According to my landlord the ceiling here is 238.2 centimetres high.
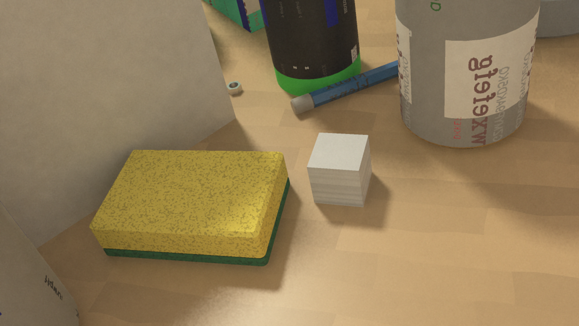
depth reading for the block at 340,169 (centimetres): 30
